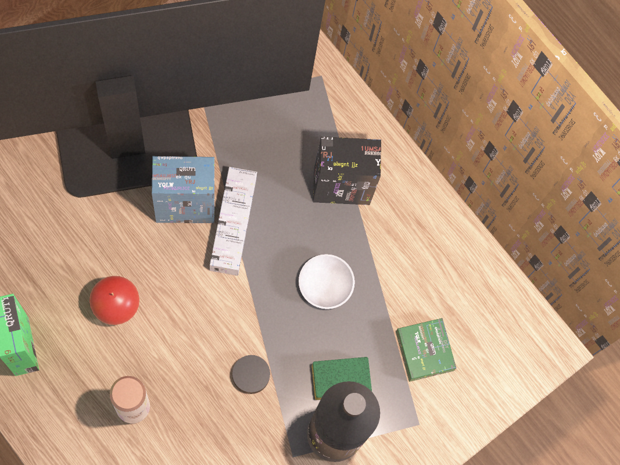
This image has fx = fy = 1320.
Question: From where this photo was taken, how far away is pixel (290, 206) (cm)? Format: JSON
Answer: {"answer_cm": 218}

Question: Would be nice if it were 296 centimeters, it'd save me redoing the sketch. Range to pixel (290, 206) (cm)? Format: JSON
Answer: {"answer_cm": 218}

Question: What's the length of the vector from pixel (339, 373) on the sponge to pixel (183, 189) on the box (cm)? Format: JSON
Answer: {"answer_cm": 38}

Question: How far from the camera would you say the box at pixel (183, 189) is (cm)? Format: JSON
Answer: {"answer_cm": 201}

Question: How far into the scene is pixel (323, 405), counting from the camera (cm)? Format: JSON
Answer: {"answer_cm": 184}

